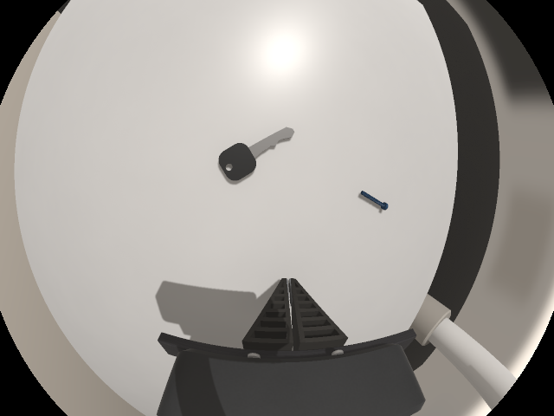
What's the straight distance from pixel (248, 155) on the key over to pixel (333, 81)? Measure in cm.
Somewhere around 7.9 centimetres.
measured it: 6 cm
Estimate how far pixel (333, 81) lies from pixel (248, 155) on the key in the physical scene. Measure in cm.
Based on your figure, 6 centimetres.
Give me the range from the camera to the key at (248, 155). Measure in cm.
7.4 centimetres from the camera.
